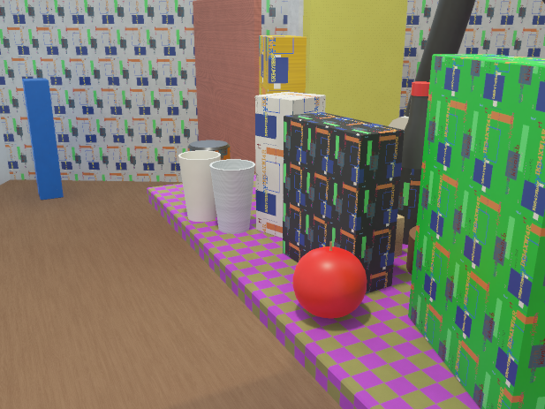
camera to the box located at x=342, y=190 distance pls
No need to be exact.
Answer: 61 cm
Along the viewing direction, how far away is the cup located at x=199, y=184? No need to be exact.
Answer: 85 cm
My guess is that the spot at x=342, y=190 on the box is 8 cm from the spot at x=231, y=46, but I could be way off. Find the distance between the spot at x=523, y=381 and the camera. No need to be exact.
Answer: 40 cm
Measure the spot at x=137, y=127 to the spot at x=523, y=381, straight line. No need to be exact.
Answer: 385 cm
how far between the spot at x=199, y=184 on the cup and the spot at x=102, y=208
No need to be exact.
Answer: 284 cm
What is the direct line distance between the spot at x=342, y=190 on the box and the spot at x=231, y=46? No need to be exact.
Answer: 219 cm
